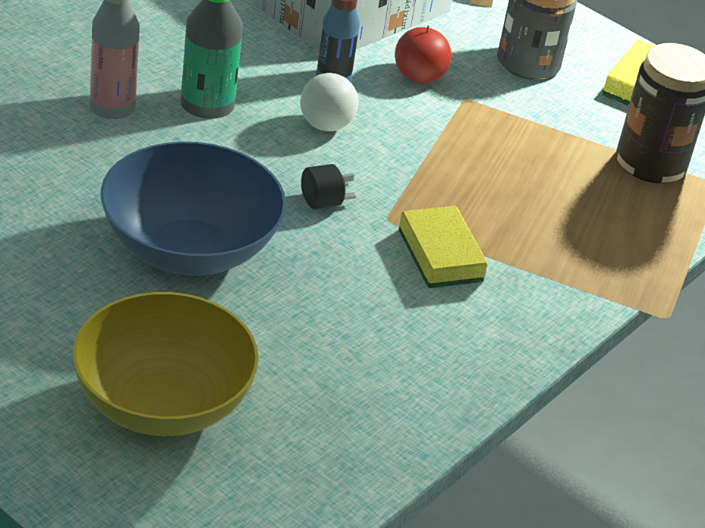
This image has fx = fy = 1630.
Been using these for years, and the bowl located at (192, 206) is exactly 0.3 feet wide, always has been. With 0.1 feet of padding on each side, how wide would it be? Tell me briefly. It works out to 0.5 feet.
